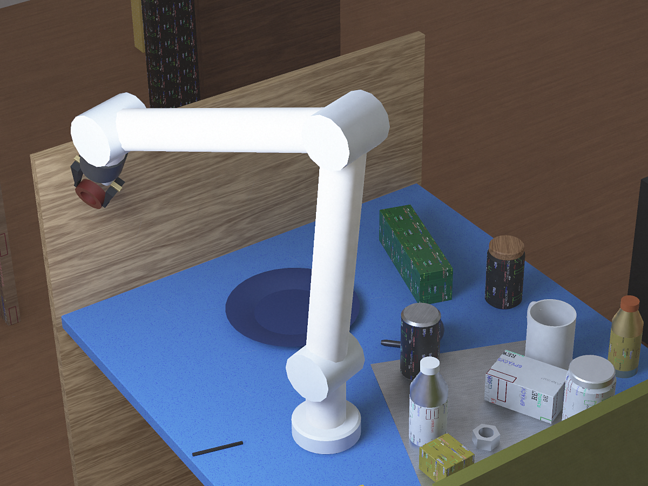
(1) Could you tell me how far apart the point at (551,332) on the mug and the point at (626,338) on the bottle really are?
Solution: 0.13 metres
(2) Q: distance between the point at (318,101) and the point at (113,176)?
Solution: About 0.56 metres apart.
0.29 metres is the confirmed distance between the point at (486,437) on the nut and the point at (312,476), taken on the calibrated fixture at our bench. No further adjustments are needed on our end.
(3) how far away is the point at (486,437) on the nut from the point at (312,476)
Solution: Straight line: 0.29 metres.
